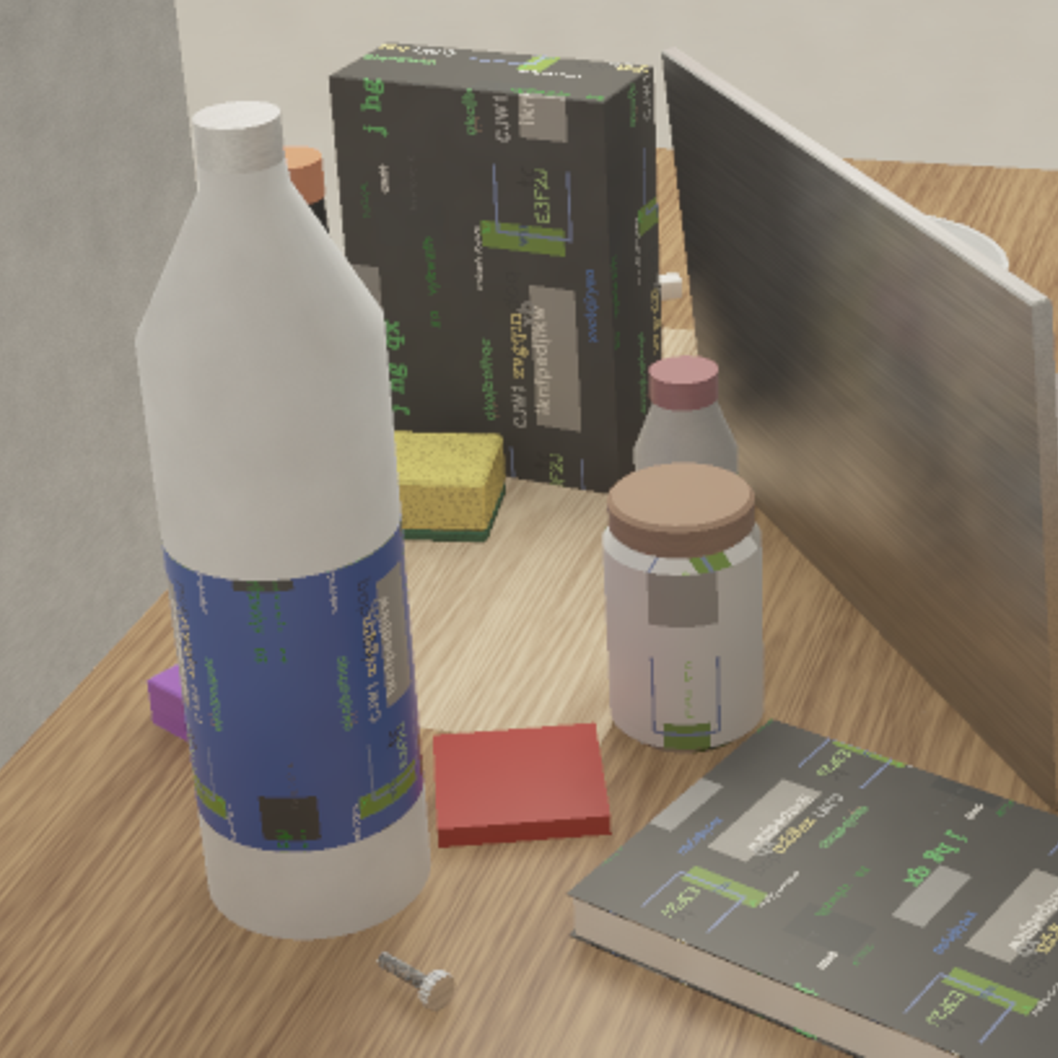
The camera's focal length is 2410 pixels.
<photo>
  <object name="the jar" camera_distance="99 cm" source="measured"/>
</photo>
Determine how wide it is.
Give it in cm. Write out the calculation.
Depth = 99.0 cm (your figure)
Opposite edges: (609, 610), (762, 607)
Apparent size = √((762 - 609)² + (610 - 607)²) = 153 px
True size = depth × apparent size / focal length = 99.0 × 153 / 2410 = 6.3 cm
